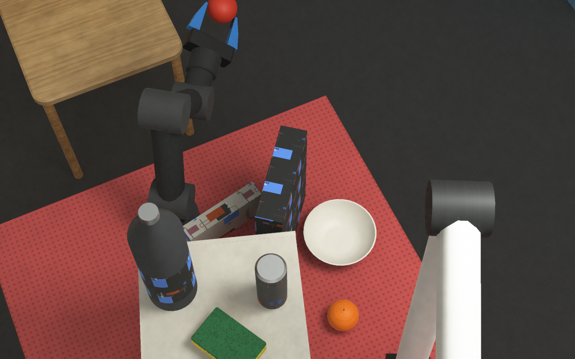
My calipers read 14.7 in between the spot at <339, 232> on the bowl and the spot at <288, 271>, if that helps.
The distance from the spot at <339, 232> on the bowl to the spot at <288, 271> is 14.7 in.
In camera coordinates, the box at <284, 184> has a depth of 67.9 in.
